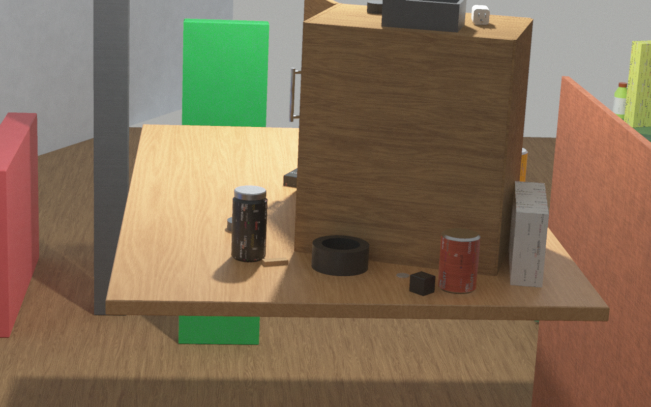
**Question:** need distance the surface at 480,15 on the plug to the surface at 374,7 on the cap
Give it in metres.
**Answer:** Approx. 0.2 meters.

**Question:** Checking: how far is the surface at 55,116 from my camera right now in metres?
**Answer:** Approx. 6.9 meters.

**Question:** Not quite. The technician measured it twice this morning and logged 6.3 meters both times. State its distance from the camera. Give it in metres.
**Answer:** 6.3 meters.

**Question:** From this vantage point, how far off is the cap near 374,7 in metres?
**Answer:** Approx. 2.6 meters.

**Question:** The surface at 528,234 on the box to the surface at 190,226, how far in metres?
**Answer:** Approx. 0.7 meters.

